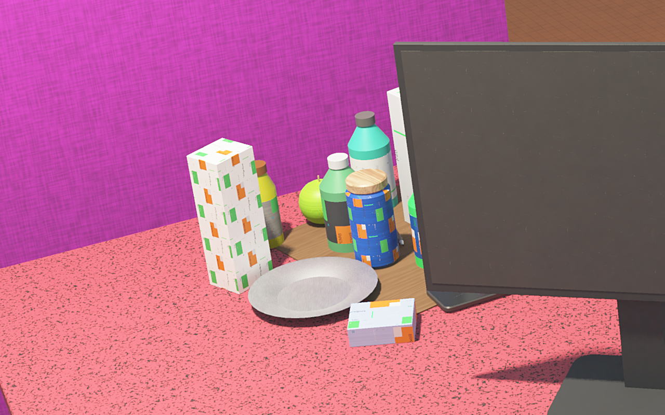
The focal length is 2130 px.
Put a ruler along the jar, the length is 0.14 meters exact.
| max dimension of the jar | 0.14 meters. |
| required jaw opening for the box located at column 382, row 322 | 0.09 meters. |
